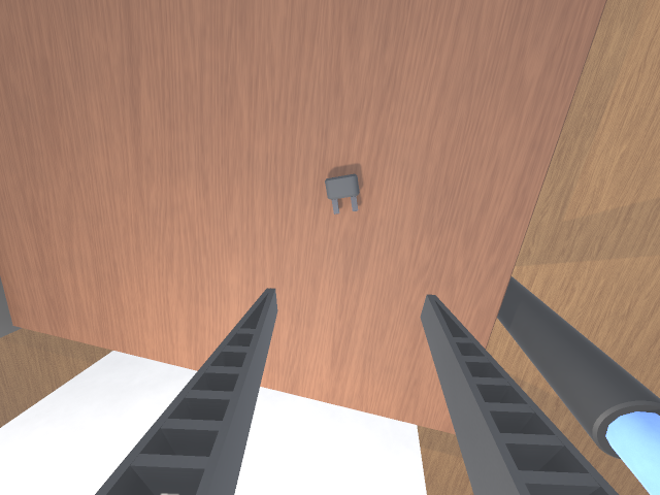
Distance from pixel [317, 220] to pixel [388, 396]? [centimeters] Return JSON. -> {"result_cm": 27}
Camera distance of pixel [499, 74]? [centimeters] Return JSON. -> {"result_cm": 26.5}
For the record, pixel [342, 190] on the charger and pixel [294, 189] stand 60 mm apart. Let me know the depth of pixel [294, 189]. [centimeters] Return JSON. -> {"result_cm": 31.6}
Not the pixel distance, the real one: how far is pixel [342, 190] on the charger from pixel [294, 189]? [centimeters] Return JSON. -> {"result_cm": 6}
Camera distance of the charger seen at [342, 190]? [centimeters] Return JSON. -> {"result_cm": 29.2}
